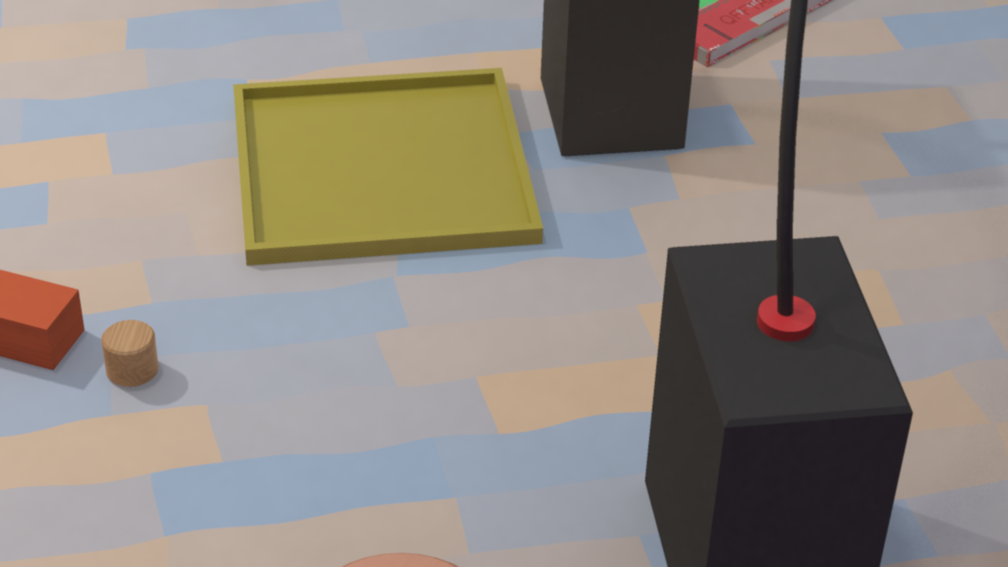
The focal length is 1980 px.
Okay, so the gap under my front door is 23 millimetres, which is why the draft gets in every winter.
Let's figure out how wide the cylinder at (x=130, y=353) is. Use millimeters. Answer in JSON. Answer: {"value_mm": 24}
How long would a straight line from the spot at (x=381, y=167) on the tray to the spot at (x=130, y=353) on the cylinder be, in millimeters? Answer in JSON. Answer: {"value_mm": 205}
